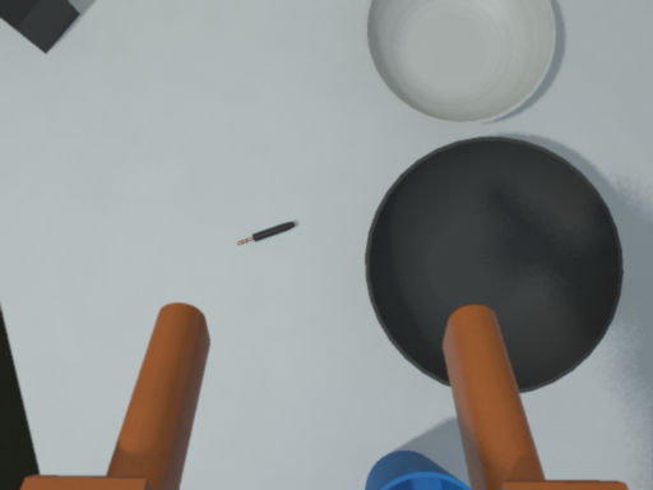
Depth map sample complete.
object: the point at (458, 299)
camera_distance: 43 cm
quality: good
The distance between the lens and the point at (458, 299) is 43 cm.
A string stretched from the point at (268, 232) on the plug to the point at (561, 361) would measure 24.3 cm.
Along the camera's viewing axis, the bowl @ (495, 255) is 43.3 cm out.
